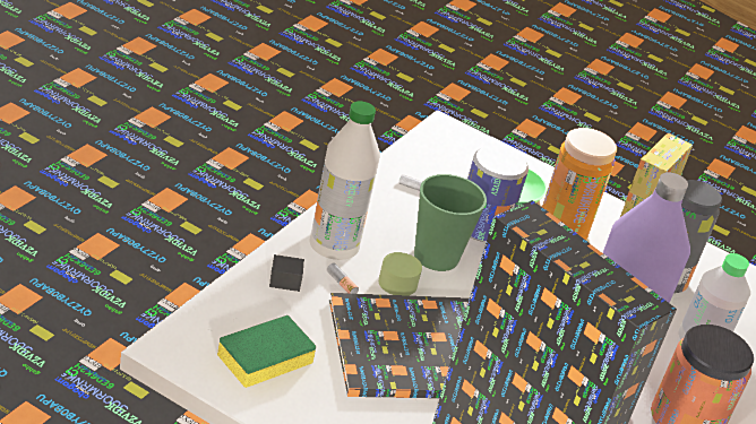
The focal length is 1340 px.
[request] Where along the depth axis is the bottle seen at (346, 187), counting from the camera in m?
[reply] About 1.62 m
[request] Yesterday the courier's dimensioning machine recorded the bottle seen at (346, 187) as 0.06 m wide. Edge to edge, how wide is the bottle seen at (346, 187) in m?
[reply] 0.06 m
